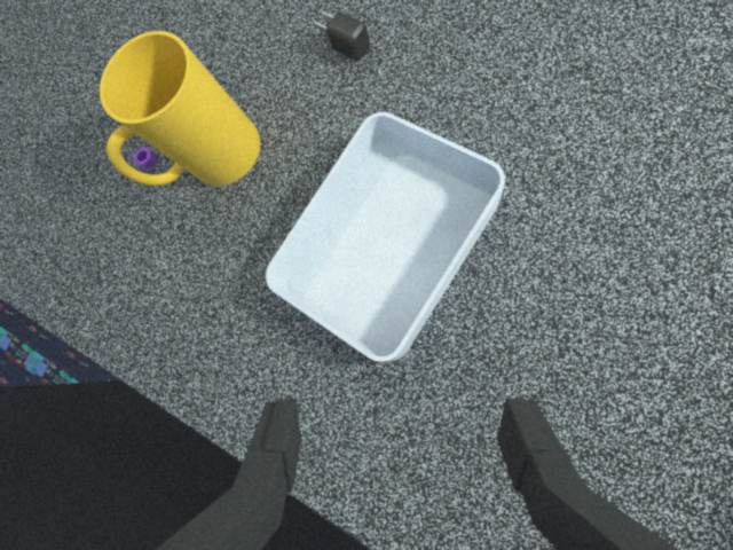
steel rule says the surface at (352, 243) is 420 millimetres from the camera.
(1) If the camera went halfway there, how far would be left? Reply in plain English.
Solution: That comes to 210 millimetres.
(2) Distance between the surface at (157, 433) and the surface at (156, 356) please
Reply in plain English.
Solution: Going straight from the surface at (157, 433) to the surface at (156, 356) covers 817 millimetres.
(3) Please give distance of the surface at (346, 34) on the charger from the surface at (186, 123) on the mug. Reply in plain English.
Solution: Between the surface at (346, 34) on the charger and the surface at (186, 123) on the mug, the distance is 203 millimetres.
